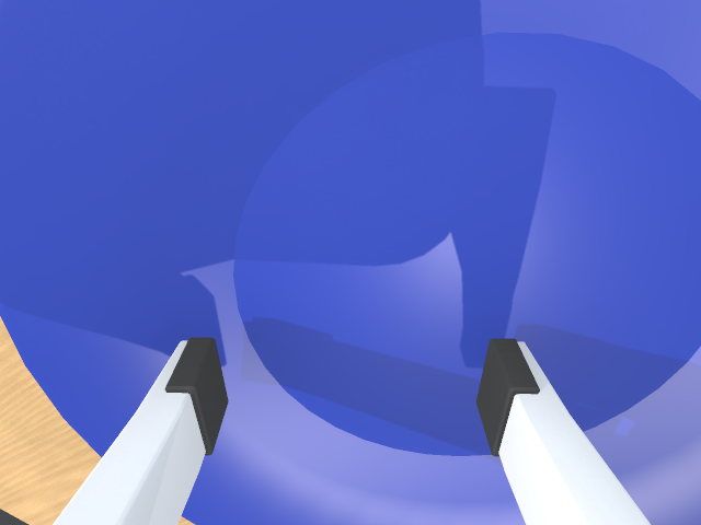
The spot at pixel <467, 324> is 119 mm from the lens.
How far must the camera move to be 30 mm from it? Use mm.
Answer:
89 mm
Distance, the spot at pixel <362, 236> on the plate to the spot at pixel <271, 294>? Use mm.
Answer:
~30 mm
